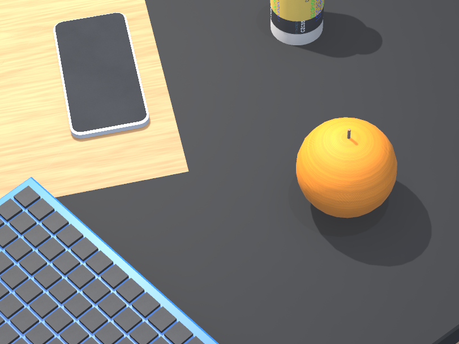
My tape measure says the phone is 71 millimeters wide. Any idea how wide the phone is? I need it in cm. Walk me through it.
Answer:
Physical size: about 7.1 cm (as stated)
So the width is 7.1 cm.
